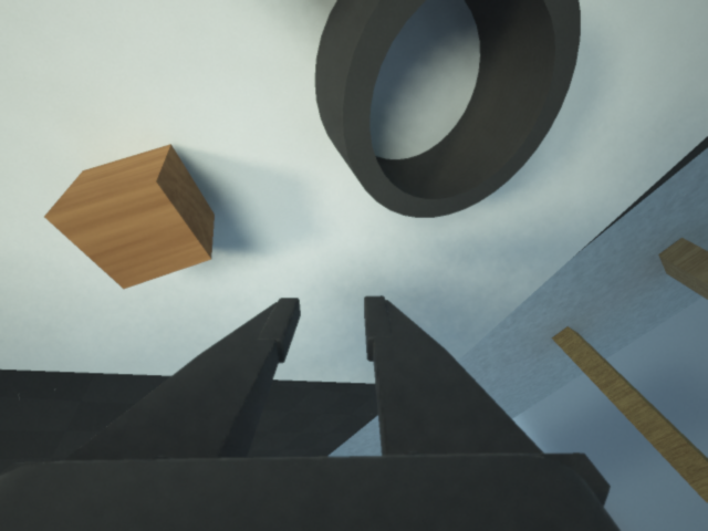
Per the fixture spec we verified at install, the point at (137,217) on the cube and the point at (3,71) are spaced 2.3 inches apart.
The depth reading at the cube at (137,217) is 4 inches.
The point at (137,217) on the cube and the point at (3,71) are 2.3 inches apart.
